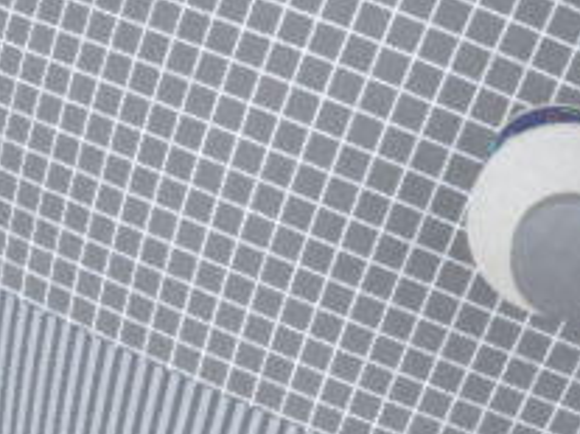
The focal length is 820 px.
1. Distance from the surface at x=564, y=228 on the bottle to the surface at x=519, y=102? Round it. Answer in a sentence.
Measured point to point, the surface at x=564, y=228 on the bottle and the surface at x=519, y=102 are 13 centimeters apart.
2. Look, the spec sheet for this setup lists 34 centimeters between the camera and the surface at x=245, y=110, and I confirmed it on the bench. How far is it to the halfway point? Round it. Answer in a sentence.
That would be 17 centimeters.
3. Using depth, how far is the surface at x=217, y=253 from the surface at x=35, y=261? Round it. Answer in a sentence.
Going straight from the surface at x=217, y=253 to the surface at x=35, y=261 covers 10 centimeters.
